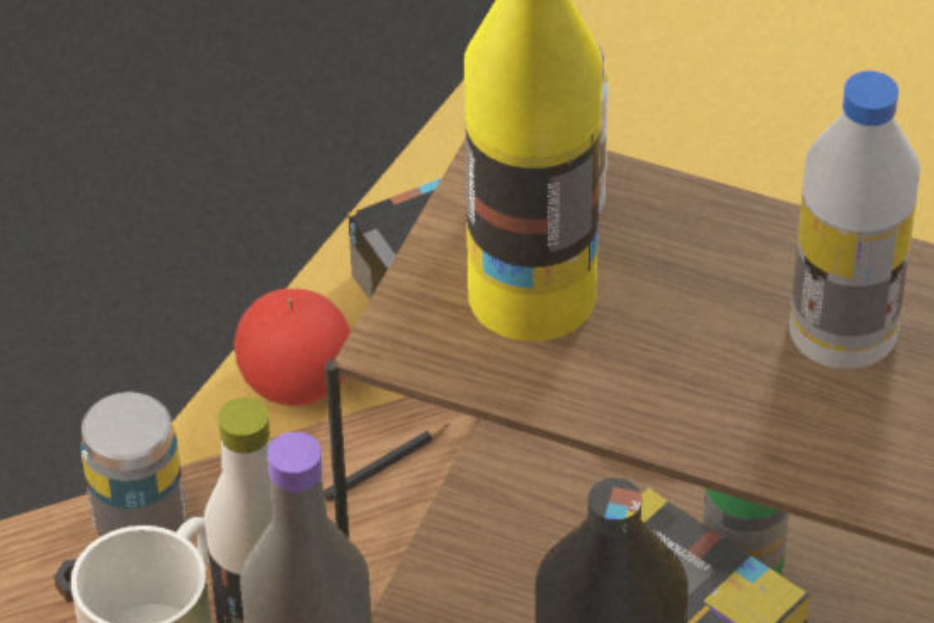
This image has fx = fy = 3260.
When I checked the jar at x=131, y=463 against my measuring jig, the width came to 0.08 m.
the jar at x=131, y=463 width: 0.08 m
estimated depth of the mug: 2.74 m
